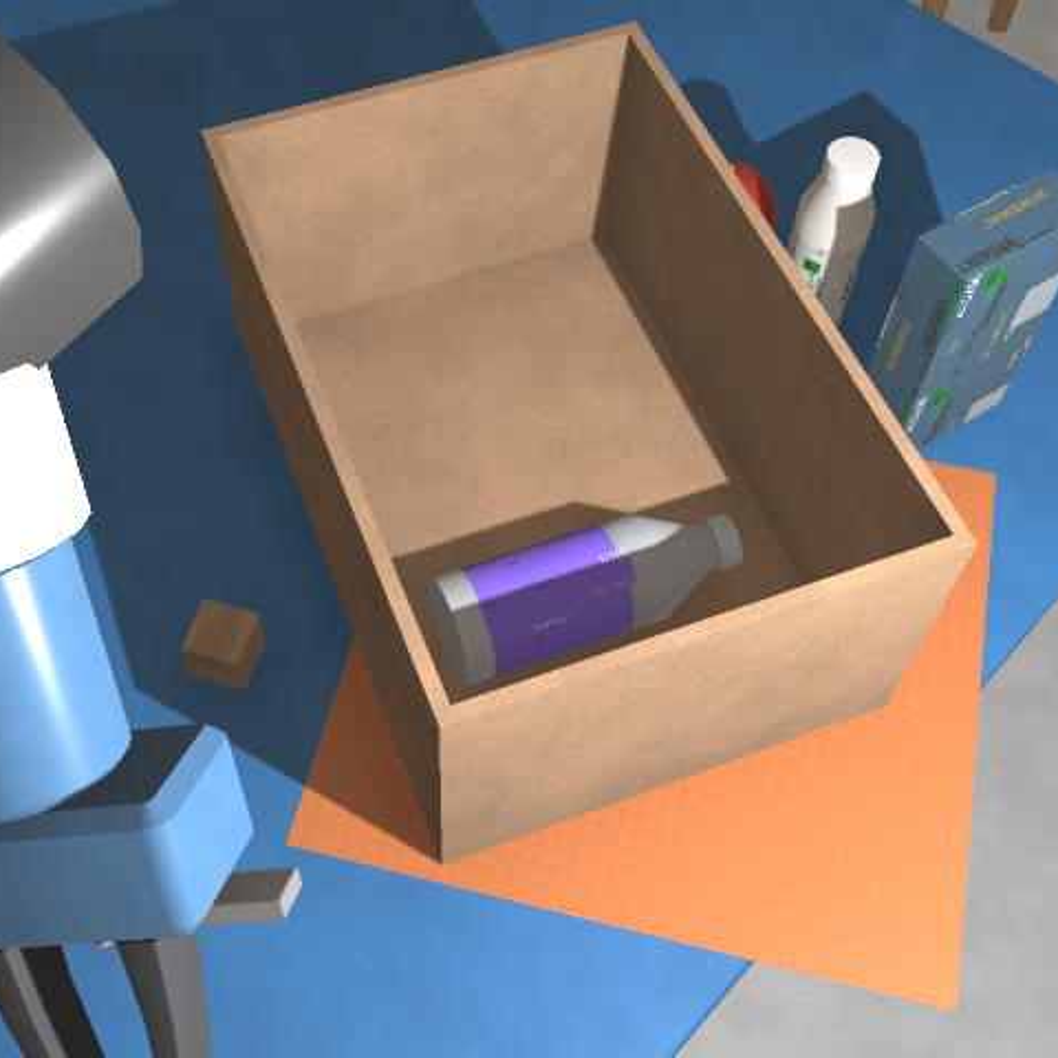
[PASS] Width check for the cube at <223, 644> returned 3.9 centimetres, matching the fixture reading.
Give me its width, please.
According to the information above, 3.9 centimetres.
